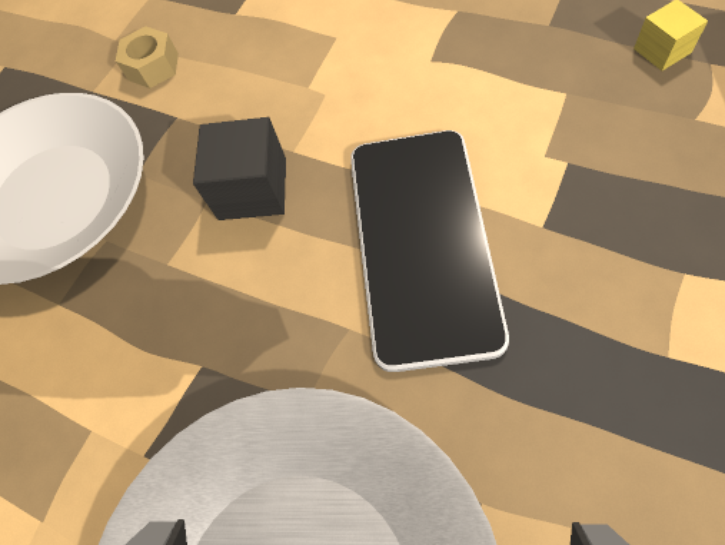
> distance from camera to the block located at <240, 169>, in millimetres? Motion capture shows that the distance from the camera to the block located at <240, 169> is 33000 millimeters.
That 33000 millimeters doesn't fit this picture. I'd estimate 337 millimeters.
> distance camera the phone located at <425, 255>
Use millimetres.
339 millimeters
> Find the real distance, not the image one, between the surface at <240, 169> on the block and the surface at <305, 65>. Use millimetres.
135 millimeters
